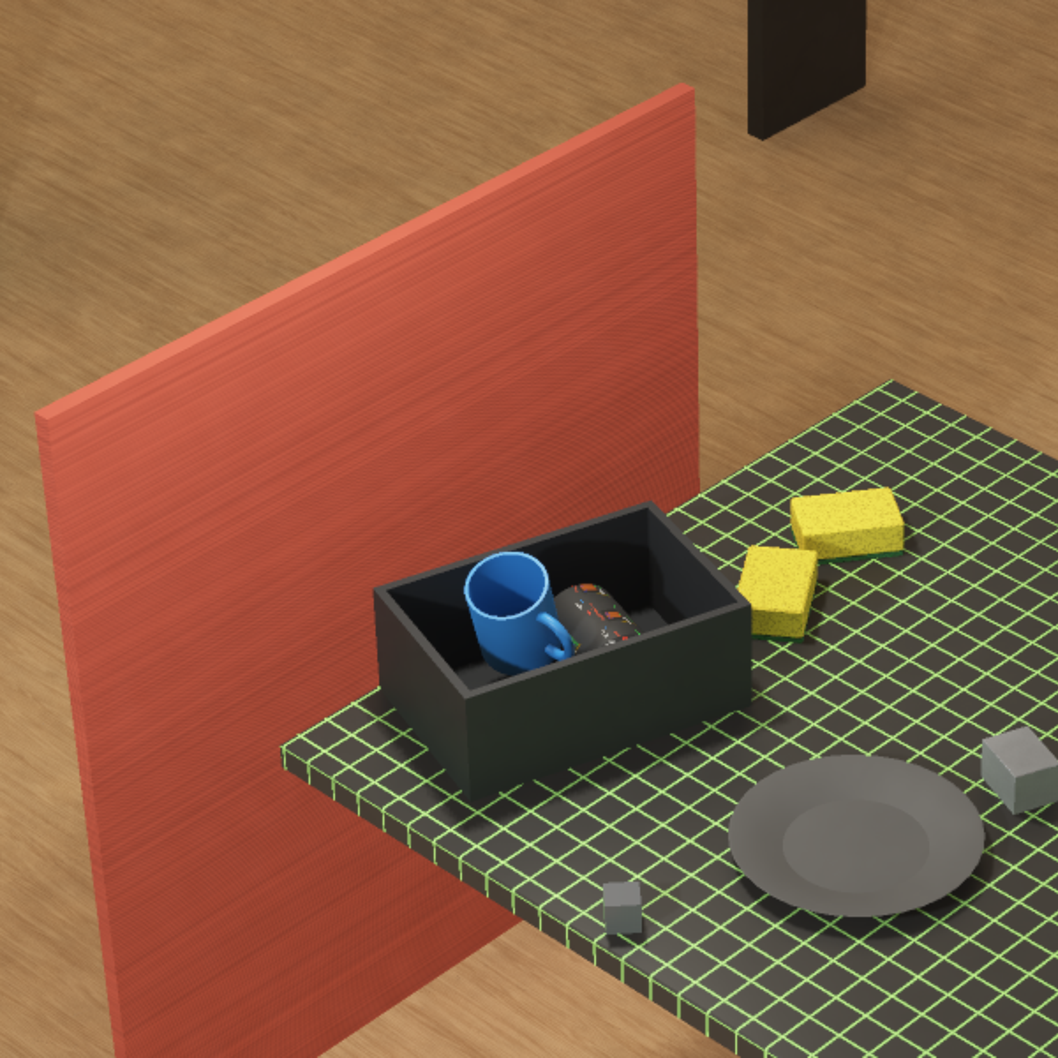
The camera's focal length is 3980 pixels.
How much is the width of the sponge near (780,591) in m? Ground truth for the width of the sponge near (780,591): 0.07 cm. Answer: I think there's been a mix-up: it looks like 0.07 m, not 0.07 cm.
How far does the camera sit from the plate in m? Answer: 3.64 m.
